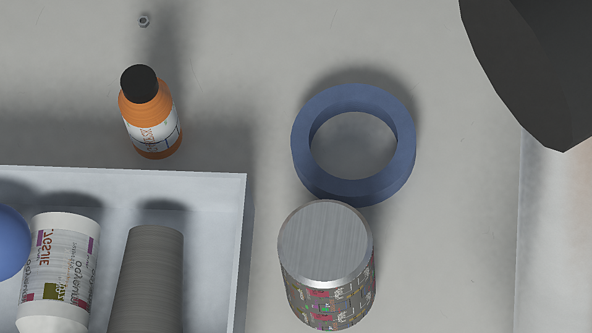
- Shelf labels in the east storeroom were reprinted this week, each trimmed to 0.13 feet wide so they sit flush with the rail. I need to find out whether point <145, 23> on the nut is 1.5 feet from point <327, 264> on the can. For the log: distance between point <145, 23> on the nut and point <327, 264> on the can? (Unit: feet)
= 1.1
